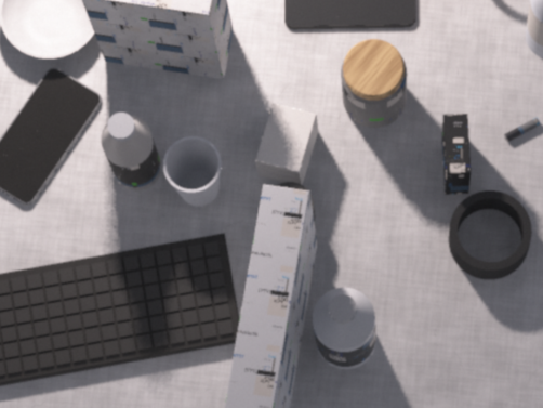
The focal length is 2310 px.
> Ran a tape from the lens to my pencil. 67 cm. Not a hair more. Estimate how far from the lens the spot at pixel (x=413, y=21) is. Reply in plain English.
276 cm from the camera.
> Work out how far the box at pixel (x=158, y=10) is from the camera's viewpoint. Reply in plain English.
Depth: 256 cm.
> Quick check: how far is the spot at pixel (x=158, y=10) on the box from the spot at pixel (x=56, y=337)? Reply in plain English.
About 40 cm apart.
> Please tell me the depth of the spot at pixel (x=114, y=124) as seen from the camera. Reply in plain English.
258 cm, roughly.
